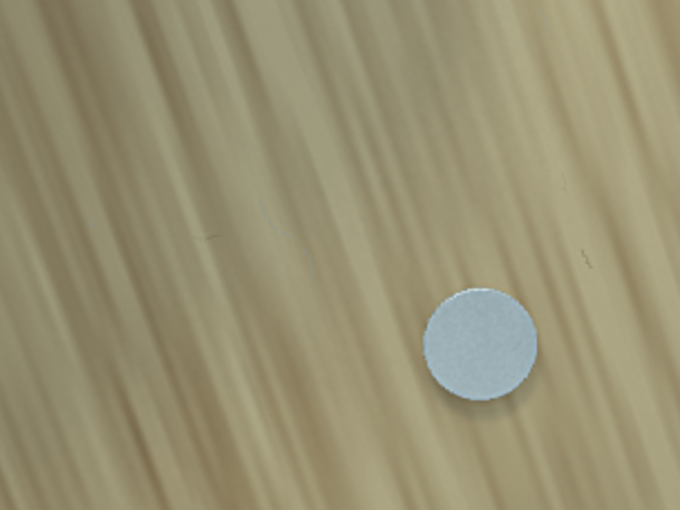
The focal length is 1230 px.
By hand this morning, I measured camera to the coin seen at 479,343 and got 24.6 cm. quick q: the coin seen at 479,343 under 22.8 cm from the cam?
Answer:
Nope.
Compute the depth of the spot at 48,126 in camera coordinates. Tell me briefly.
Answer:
The camera is 24.2 cm from the spot at 48,126.
